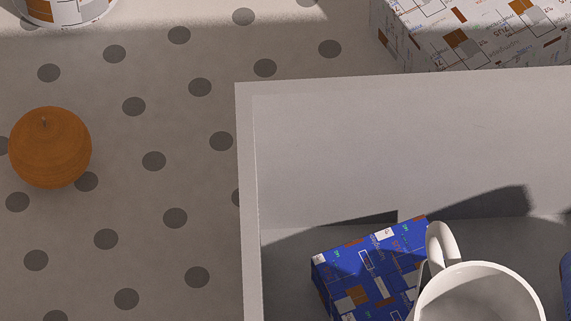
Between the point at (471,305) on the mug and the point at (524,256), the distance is 0.14 m.
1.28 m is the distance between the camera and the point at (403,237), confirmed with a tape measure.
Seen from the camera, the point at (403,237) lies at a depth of 1.28 m.
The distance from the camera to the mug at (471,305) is 1.18 m.
